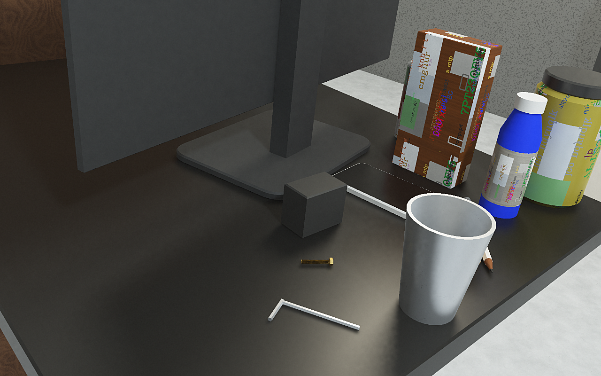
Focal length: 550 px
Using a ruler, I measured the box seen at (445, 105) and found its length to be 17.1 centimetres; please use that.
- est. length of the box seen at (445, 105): 17.1 centimetres
